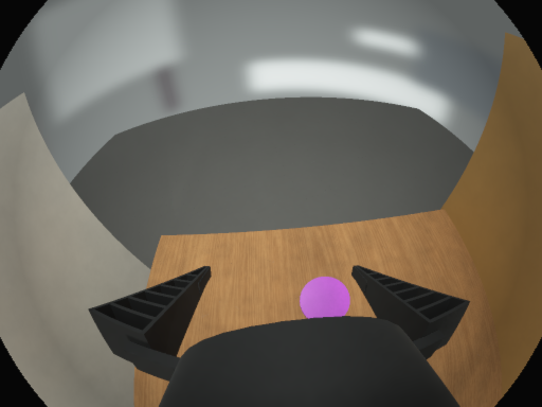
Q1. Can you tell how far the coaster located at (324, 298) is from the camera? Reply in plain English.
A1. The depth is 32.5 centimetres.

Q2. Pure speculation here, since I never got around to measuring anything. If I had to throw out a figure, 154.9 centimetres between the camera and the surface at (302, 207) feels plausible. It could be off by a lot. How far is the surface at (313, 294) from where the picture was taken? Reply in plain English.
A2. It's roughly 33.4 centimetres from the lens.

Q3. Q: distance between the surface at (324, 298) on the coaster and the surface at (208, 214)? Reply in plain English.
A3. Around 140.8 centimetres, point to point.

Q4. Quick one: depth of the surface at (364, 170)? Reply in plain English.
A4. 185.2 centimetres from the camera.

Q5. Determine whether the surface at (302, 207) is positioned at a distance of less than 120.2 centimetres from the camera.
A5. No.

